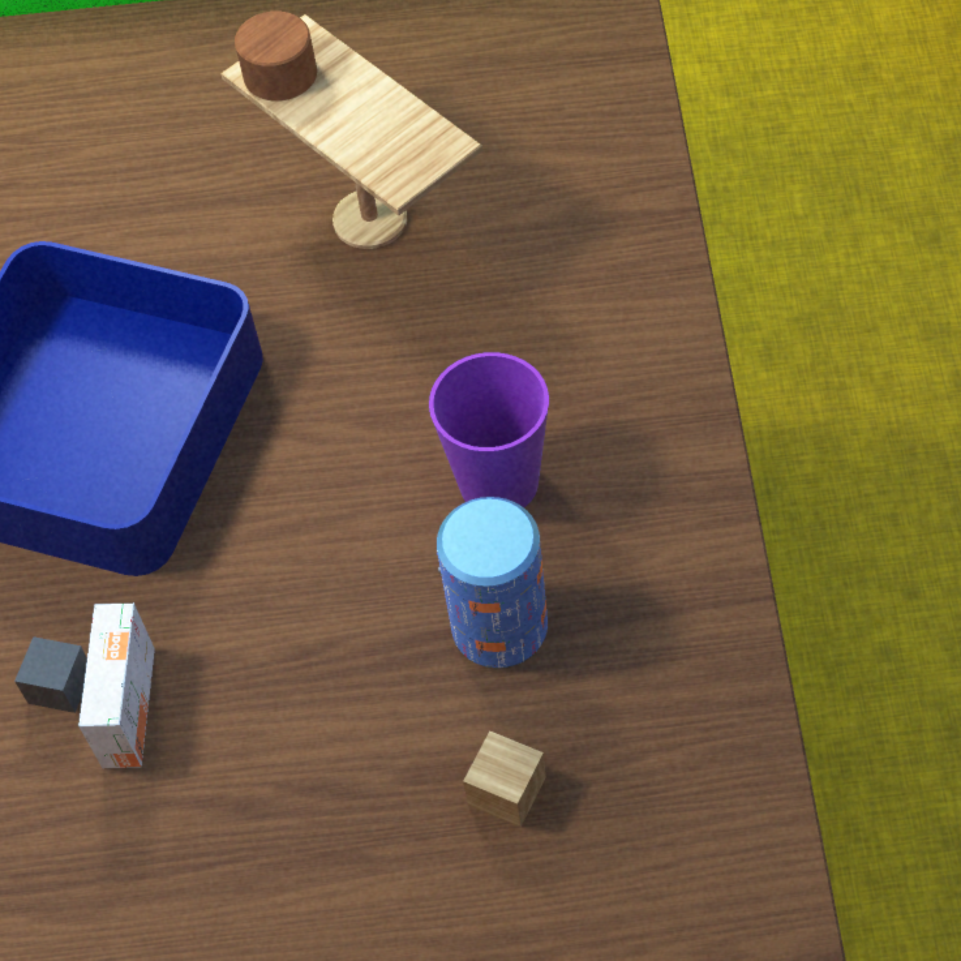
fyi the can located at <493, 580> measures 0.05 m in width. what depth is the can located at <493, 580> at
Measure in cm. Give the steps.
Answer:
True size = 5.0 cm, as given
Edges: (443, 587), (543, 577)
Apparent size = sqrt((543 - 443)^2 + (587 - 577)^2) = 100 px
Focal length ≈ 2010 px
Depth = focal length * true size / apparent size = 2010 * 5.0 / 100 = 100.5 cm
